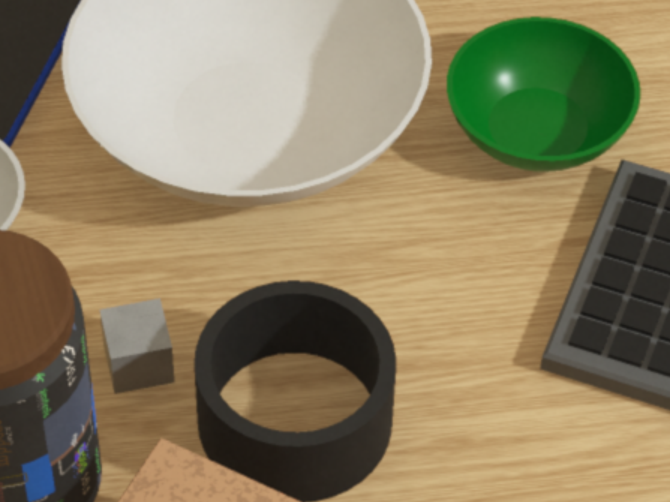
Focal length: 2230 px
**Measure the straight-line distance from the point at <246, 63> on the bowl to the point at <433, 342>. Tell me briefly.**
Roughly 19.9 cm in a straight line.

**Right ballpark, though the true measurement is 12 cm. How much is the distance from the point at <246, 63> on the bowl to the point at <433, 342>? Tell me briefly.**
You said it's 12 cm.

